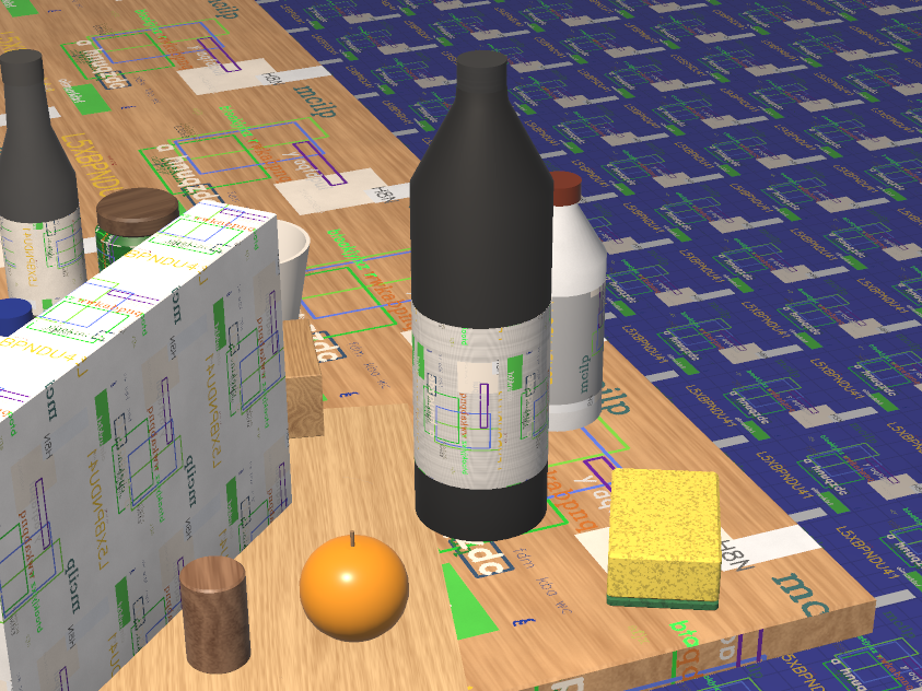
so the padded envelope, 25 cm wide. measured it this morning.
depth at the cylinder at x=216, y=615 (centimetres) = 122
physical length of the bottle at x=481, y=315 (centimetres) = 32
